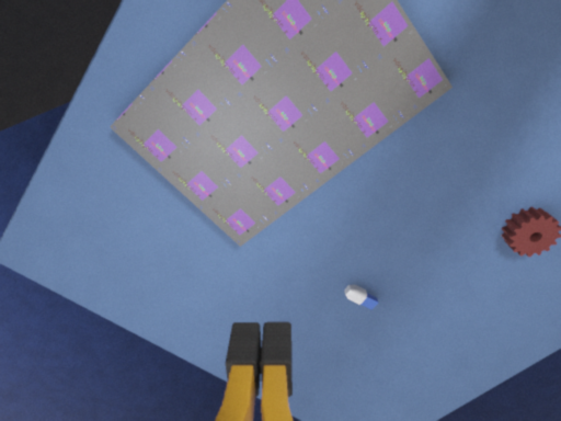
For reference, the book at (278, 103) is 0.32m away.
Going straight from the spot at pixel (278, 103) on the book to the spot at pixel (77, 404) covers 1.89m.
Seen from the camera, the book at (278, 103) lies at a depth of 0.32m.
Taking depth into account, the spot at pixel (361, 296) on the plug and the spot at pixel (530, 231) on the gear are 0.18m apart.
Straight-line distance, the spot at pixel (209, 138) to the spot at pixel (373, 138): 0.15m.
